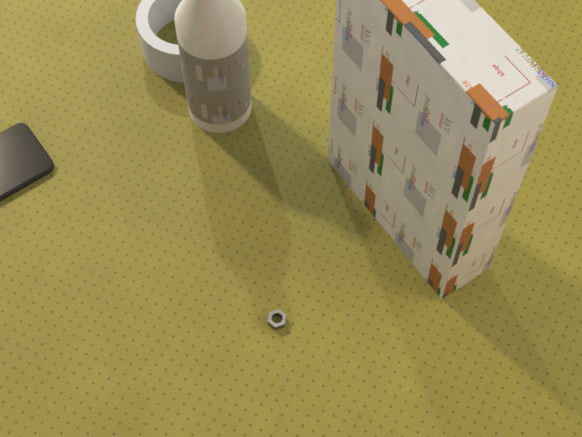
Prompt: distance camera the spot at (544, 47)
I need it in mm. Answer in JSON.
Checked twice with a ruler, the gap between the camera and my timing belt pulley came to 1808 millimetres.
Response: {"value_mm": 1117}

